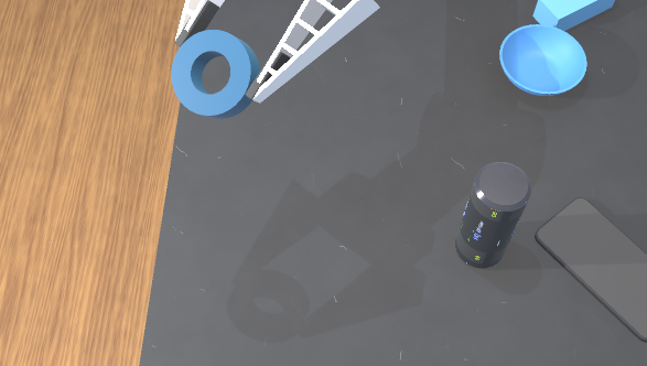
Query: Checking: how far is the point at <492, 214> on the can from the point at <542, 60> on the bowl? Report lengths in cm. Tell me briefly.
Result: Somewhere around 31.5 cm.
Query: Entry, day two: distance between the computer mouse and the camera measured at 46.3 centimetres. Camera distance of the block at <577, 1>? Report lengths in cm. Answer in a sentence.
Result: It's 101.7 cm away.
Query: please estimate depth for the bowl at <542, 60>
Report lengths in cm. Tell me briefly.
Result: Roughly 100.7 cm from the viewpoint.
